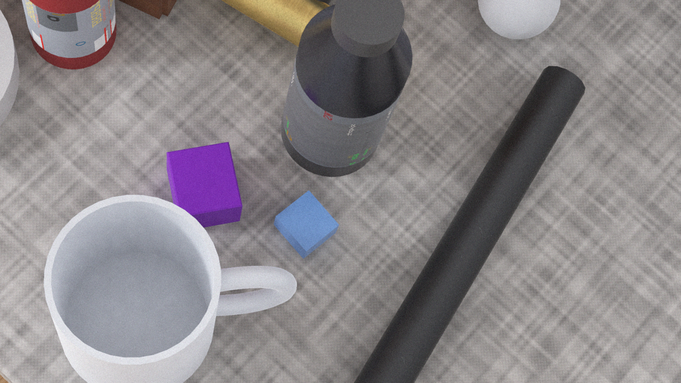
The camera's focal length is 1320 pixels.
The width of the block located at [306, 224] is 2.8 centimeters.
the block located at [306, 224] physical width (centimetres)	2.8
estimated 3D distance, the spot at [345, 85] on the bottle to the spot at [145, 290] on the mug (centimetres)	17.6
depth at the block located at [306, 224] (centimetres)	76.5
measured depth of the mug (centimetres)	75.3
